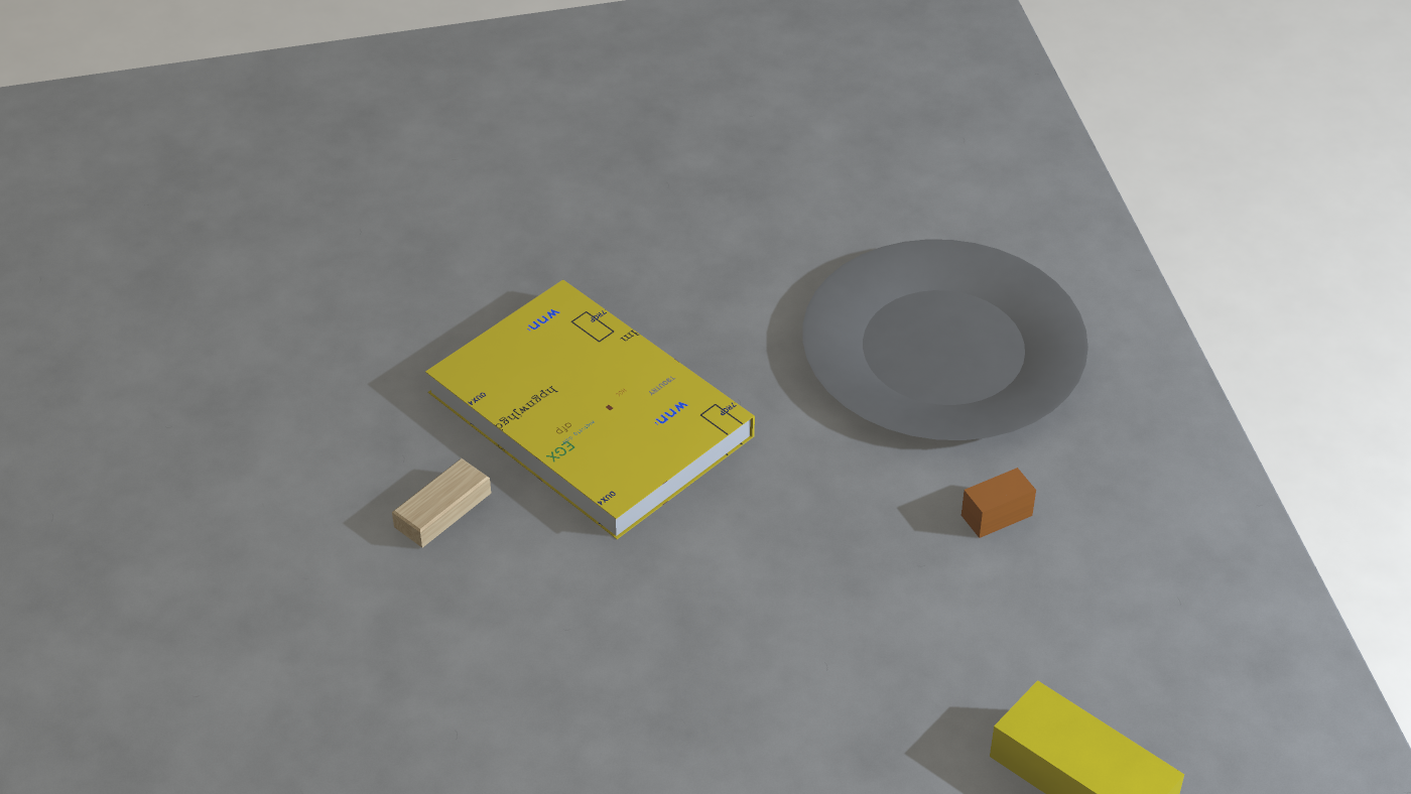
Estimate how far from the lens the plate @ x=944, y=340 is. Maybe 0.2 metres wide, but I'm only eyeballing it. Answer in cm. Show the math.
True size ≈ 20.7 cm
Edges: (802, 339), (1086, 339)
Size in pixels = 1086 − 802 = 284 px
Focal length ≈ 2390 px
Distance = focal length × true size / size in pixels = 2390 × 20.7 / 284 = 174.2 cm
